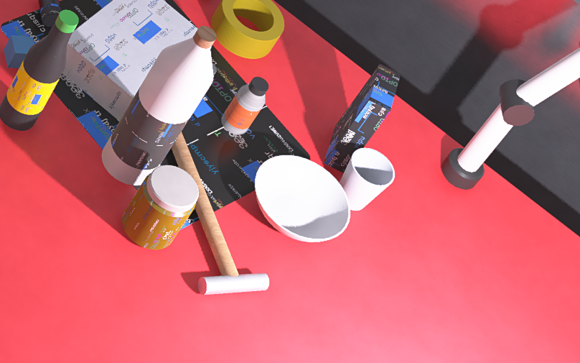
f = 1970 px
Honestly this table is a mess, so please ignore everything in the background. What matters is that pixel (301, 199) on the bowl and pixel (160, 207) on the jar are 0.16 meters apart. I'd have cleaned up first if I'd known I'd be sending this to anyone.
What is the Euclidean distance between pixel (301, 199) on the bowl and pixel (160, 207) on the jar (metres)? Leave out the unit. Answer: 0.16
